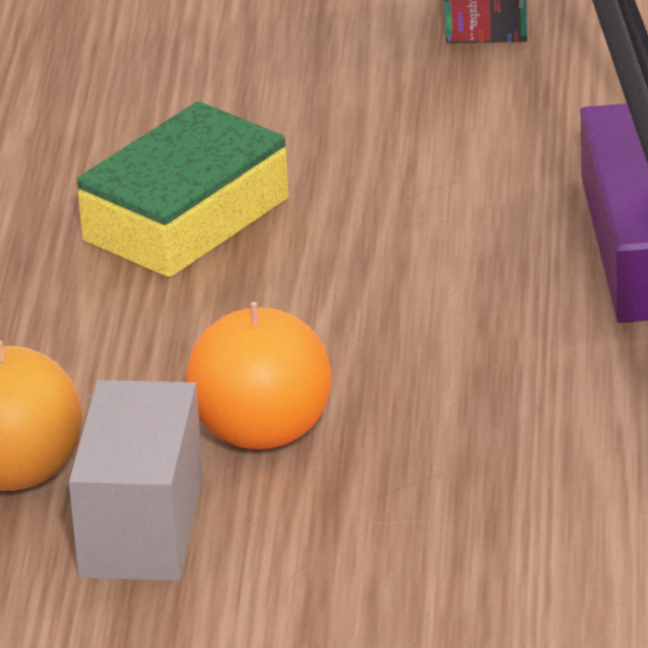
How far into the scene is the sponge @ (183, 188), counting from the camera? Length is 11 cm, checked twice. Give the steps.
Actual span ~ 11.0 cm (given)
Endpoints: (95, 245), (273, 131)
Span in pixels = sqrt((273 - 95)**2 + (245 - 131)**2) = 211 px
Focal length ~ 4110 px
Depth = focal length * actual span / span in pixels = 4110 * 11.0 / 211 = 214.3 cm
